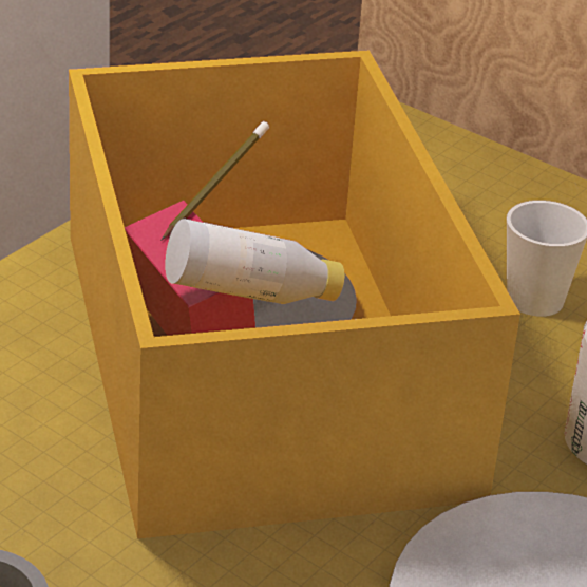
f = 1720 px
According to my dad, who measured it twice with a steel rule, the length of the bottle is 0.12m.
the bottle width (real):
0.04m
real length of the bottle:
0.12m
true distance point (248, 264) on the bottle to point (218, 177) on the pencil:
0.12m
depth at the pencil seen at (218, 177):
1.21m
